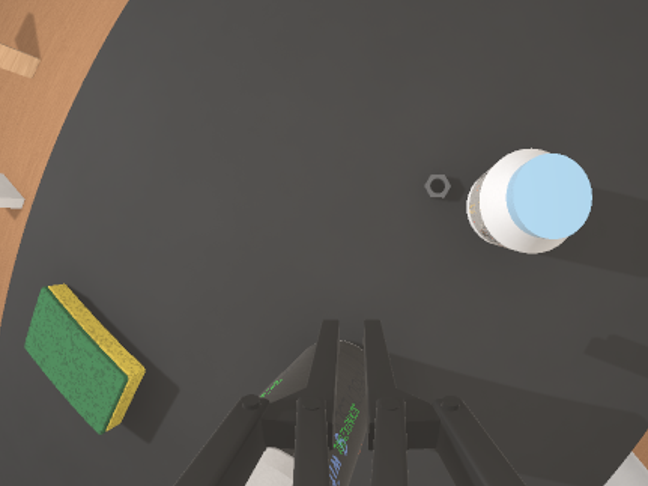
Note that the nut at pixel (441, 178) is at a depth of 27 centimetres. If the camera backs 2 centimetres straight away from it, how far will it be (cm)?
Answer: 29 centimetres
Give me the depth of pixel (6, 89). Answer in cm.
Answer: 162.9 centimetres
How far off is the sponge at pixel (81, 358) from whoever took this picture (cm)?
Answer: 32.6 centimetres
